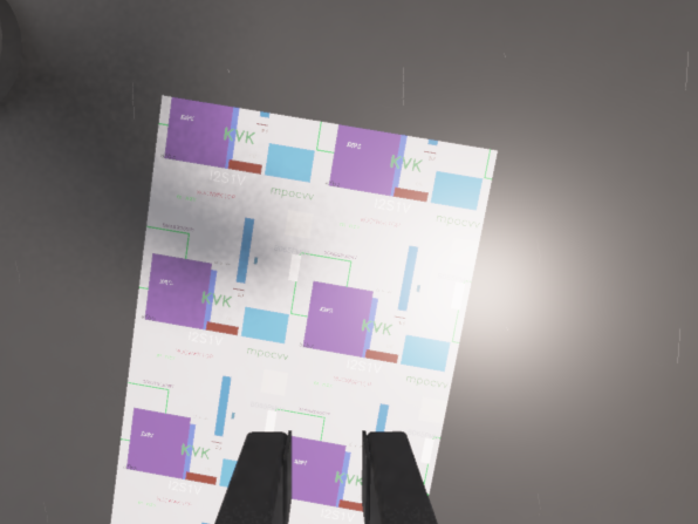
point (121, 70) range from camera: 30 cm
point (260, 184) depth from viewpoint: 31 cm
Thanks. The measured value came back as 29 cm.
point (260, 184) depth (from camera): 29 cm
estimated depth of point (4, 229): 30 cm
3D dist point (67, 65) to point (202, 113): 8 cm
